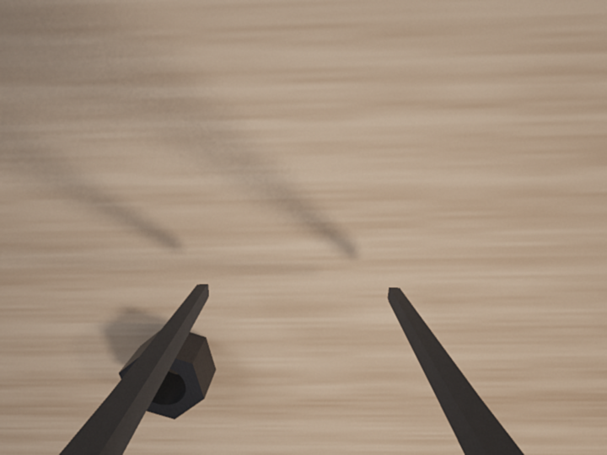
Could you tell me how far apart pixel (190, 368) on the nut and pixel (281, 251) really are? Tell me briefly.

approx 7.3 cm

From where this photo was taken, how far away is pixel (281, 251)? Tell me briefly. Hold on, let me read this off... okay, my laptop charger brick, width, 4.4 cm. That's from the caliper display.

Looks like 15 cm.

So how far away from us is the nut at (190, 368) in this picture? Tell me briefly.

Around 14.7 cm.

